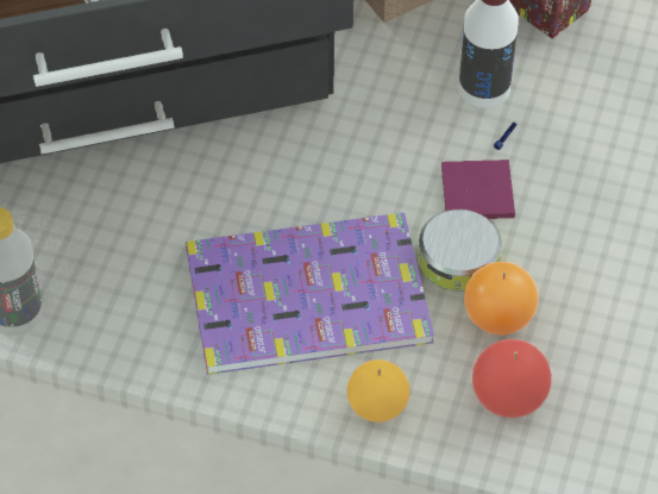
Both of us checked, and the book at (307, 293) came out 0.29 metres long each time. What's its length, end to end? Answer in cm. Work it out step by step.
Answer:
Actual size = 29.0 cm (as stated)
Answer: 29.0 cm
